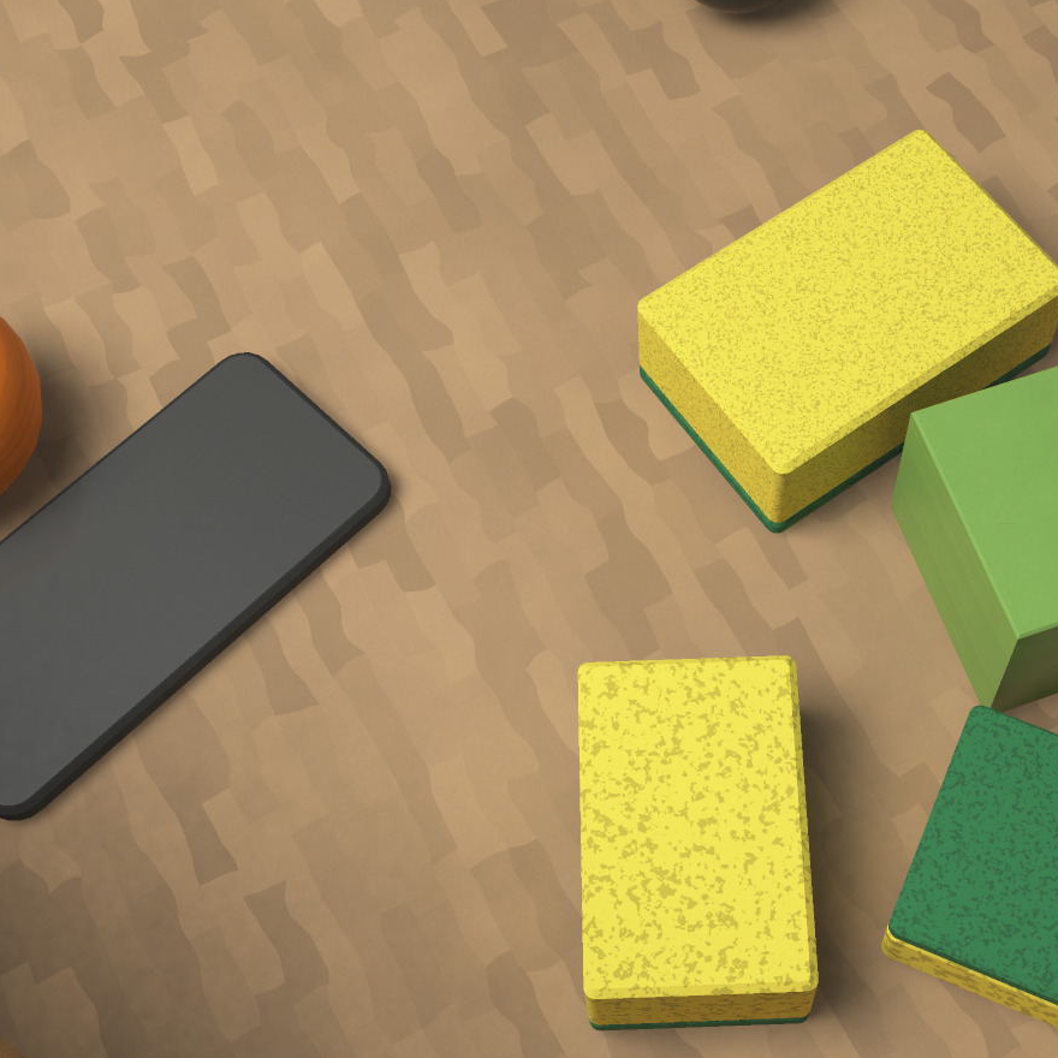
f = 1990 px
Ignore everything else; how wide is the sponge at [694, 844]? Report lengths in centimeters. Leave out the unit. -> 5.6
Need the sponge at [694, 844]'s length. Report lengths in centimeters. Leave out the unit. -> 9.2
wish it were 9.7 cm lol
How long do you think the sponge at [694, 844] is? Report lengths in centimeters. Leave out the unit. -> 9.2
